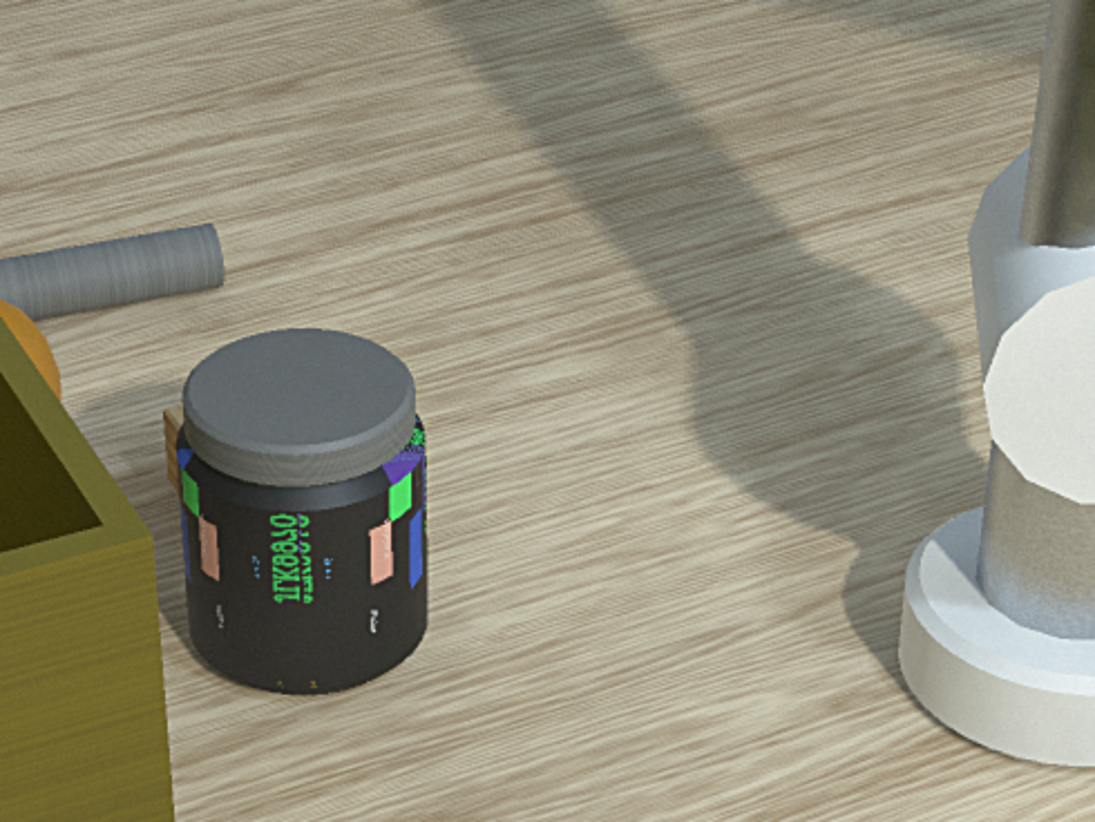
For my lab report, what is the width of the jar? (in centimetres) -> 7.5cm
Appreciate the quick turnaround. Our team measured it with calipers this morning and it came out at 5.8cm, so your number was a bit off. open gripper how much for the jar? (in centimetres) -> 5.8cm
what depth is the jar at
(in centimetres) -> 69.4cm
